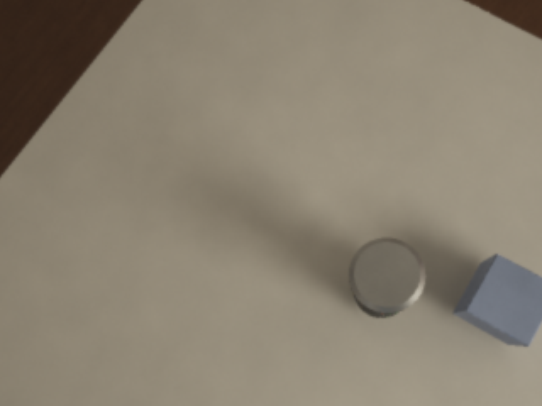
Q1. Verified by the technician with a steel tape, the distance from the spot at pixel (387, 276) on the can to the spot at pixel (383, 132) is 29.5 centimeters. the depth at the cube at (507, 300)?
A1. 46.3 centimeters.

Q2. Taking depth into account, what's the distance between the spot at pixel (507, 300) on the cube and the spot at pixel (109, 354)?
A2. 53.3 centimeters.

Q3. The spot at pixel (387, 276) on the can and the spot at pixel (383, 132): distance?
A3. 29.5 centimeters.

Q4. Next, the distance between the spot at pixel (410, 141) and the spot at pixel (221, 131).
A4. 28.3 centimeters.

